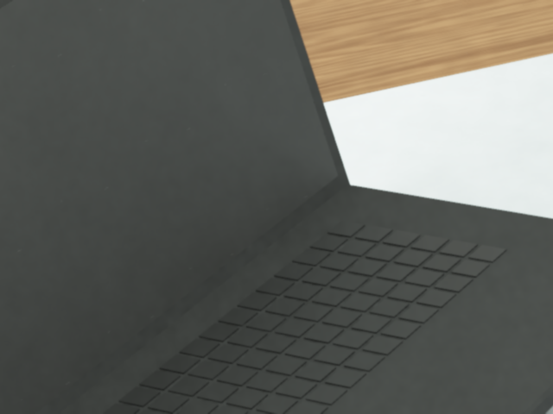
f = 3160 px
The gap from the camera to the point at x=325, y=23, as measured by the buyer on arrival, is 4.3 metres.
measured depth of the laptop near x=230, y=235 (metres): 1.7
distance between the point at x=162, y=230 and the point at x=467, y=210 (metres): 0.2
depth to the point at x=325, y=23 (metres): 4.3
